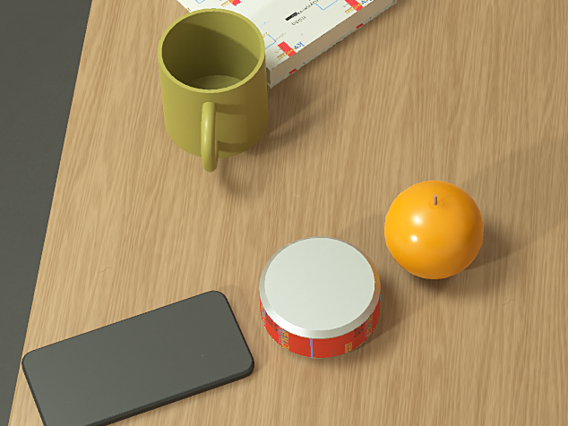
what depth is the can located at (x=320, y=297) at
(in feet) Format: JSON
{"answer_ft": 5.6}
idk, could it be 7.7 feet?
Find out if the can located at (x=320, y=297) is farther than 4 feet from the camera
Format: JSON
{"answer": true}
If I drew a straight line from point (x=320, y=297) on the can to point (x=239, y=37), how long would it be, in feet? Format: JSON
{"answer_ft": 0.7}
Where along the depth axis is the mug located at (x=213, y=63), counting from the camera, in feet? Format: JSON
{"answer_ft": 6.1}
